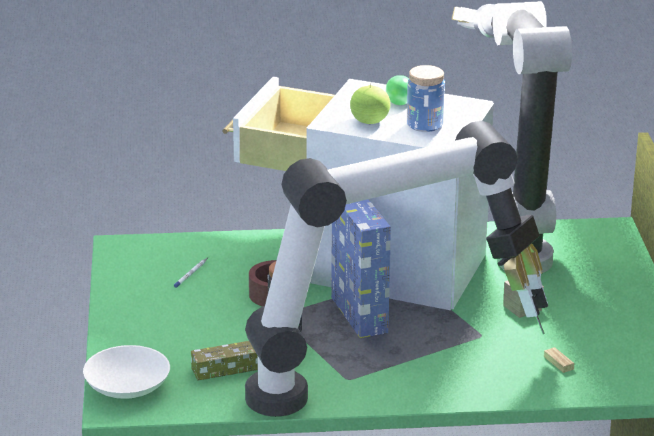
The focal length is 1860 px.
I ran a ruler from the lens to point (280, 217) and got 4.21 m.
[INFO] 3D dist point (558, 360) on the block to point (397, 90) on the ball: 0.48 m
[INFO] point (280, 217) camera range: 4.21 m
